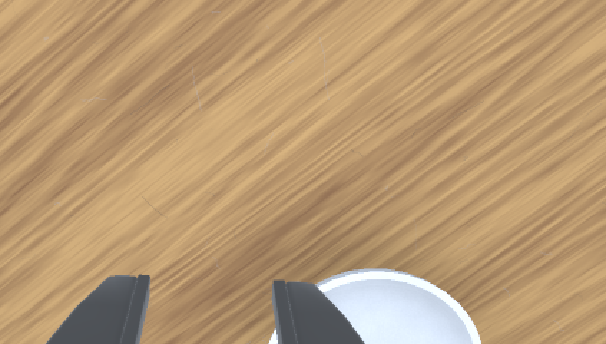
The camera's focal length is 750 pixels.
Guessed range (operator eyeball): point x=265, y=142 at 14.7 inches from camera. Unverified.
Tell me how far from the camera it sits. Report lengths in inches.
Approximately 11.5 inches
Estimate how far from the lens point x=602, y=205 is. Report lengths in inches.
Approximately 12.4 inches
